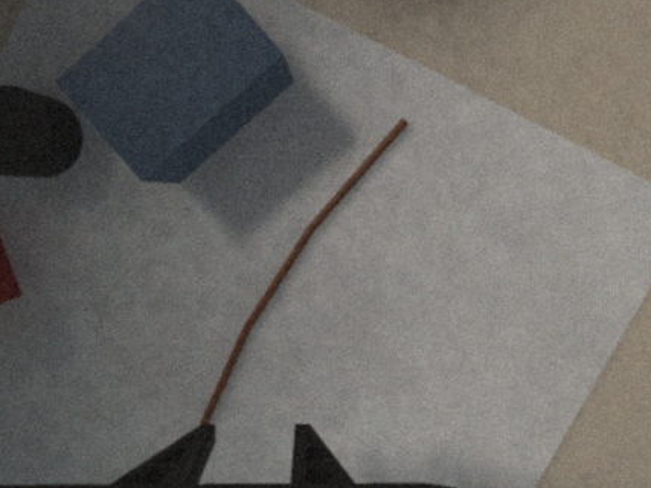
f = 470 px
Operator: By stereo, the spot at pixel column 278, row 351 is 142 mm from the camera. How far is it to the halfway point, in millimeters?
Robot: Going by the figure you gave, it's 71mm.
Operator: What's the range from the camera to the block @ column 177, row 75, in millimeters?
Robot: The block @ column 177, row 75 sits 107mm from the camera.
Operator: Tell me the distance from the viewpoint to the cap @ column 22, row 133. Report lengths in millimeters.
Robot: The camera sees the cap @ column 22, row 133 at a depth of 121mm.
